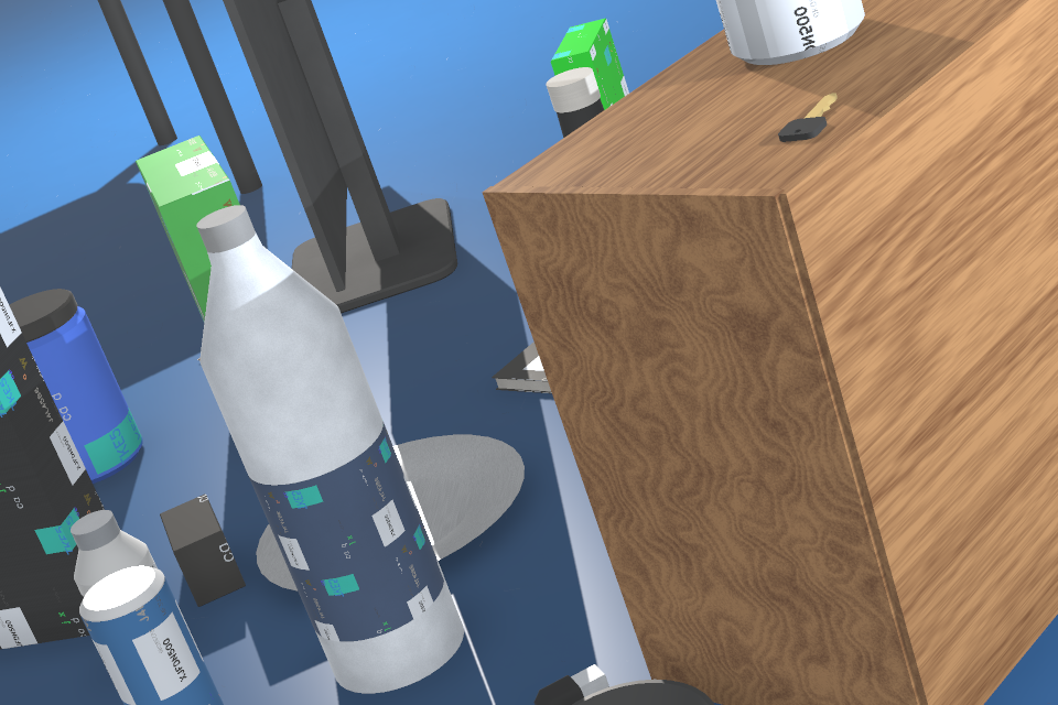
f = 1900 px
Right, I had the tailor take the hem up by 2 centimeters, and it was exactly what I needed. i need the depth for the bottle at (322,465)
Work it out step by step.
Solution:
Real size ≈ 31.7 cm
Opposite edges: (216, 211), (417, 681)
Apparent size = √((417 − 216)² + (681 − 211)²) = 511 px
Depth = focal length × real size / apparent size = 1900 × 31.7 / 511 = 117.9 cm
